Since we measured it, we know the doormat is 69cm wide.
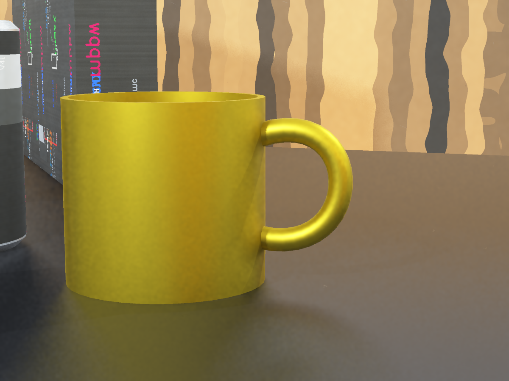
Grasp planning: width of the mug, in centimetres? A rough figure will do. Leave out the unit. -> 12
